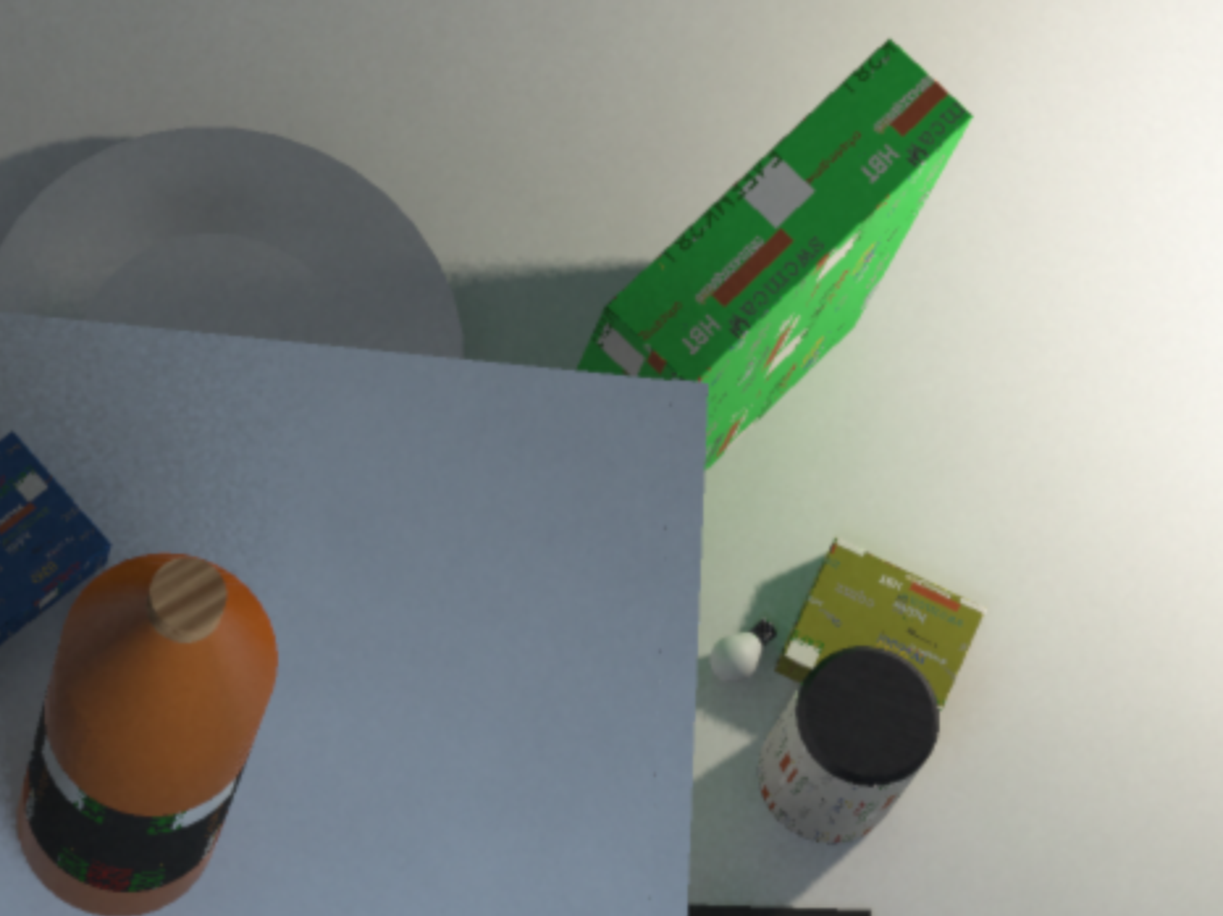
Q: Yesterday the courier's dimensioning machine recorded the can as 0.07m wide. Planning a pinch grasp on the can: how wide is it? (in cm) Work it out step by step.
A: True span = 7.0 cm (as stated)
No estimate is needed, so the answer is 7.0 cm.
